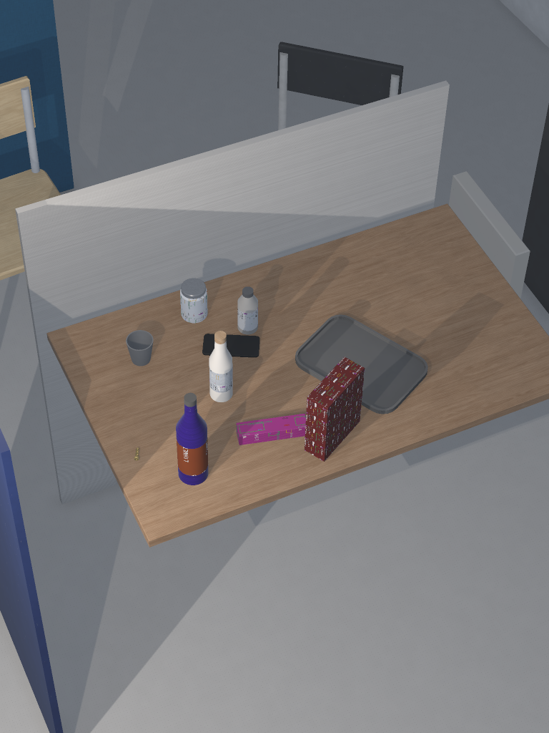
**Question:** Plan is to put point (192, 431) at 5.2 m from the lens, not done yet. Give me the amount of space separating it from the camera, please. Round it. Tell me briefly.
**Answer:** It's roughly 3.7 m from the lens.

